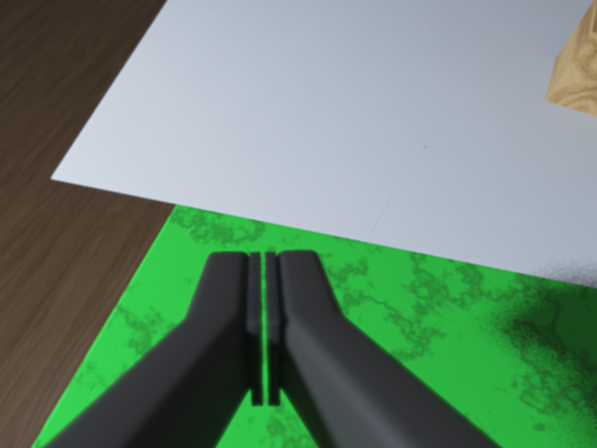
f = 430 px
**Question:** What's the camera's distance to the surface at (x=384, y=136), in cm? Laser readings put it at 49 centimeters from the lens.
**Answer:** 49 centimeters

